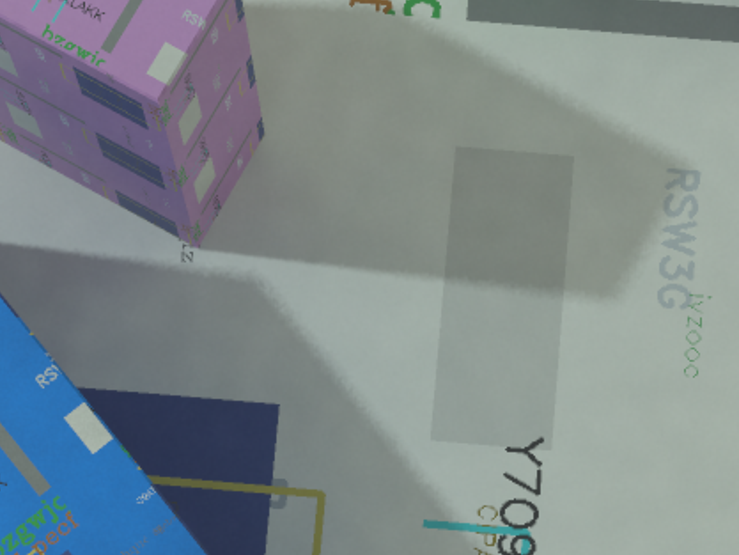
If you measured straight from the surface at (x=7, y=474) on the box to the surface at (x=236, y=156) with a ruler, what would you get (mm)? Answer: 188 millimeters
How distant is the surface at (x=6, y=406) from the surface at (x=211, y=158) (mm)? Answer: 144 millimeters
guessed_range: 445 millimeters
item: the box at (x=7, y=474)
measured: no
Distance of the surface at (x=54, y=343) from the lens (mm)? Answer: 1132 millimeters
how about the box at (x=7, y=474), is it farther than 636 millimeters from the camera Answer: yes
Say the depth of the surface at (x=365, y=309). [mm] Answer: 1133 millimeters
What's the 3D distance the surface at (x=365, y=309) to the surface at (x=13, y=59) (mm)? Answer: 165 millimeters
